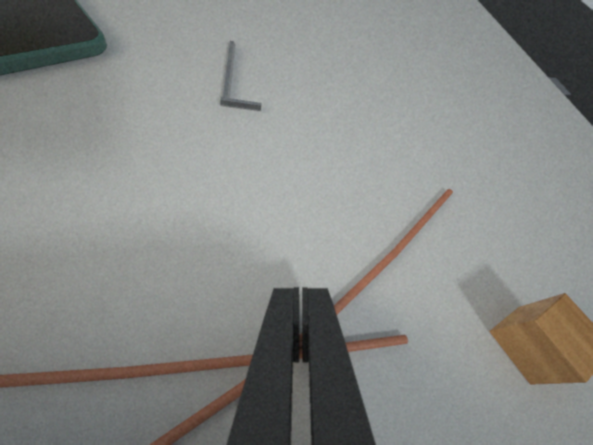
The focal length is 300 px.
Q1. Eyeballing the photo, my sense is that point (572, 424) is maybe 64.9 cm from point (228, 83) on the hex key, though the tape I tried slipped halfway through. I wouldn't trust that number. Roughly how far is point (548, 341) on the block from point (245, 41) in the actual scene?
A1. about 22.2 cm

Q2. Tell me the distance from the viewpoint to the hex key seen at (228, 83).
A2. about 16.4 cm

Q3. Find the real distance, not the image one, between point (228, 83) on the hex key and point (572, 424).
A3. about 21.5 cm

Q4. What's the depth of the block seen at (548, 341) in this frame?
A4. about 10.3 cm

